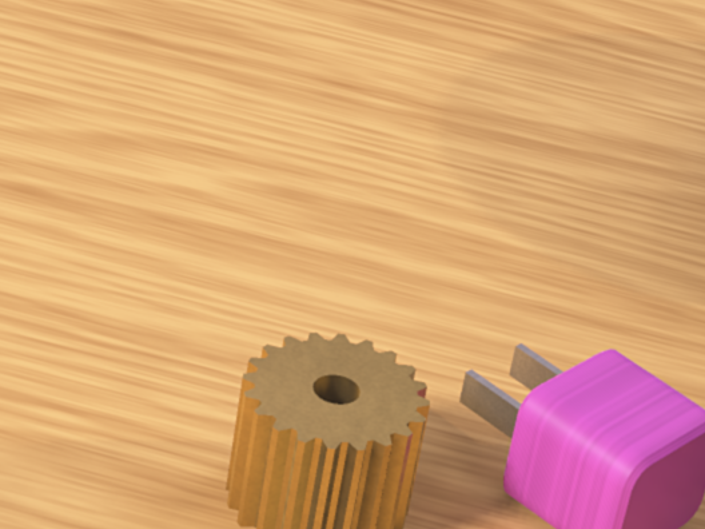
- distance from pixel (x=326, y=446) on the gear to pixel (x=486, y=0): 8 inches
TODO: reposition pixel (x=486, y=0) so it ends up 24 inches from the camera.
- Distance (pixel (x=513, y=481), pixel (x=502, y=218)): 3 inches
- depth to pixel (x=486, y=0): 22 inches
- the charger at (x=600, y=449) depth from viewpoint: 16 inches
